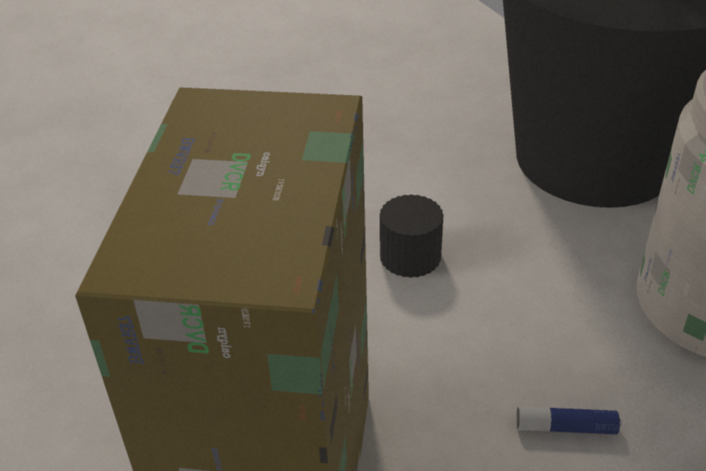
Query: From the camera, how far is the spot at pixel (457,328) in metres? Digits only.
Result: 0.445
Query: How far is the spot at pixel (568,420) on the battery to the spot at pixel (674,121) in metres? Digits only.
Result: 0.176
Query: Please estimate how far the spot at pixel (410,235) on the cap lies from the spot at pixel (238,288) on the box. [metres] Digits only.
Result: 0.227
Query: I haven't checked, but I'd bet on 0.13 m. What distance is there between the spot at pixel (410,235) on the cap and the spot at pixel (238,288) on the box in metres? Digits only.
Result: 0.227
